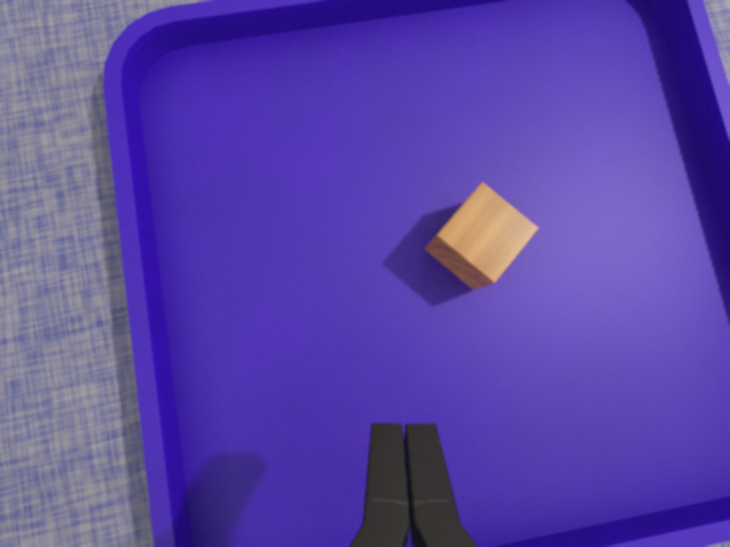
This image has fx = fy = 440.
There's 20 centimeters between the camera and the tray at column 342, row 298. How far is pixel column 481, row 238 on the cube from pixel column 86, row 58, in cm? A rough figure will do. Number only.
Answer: 21
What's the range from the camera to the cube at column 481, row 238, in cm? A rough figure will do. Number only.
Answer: 18
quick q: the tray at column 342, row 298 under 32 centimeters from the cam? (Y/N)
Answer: Y
